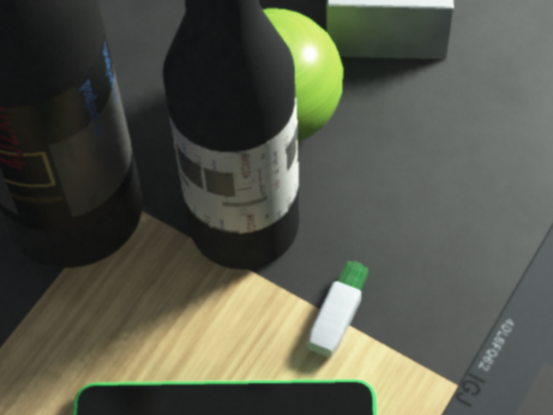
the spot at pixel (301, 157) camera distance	727 mm.
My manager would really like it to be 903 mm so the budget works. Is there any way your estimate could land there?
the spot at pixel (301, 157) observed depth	727 mm.
